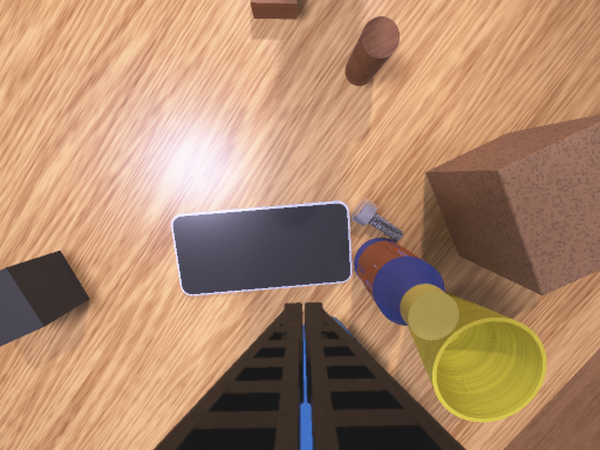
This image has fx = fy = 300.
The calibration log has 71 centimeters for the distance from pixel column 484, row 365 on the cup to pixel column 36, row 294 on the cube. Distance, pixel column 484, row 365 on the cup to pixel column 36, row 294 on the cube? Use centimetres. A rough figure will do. 71 centimeters
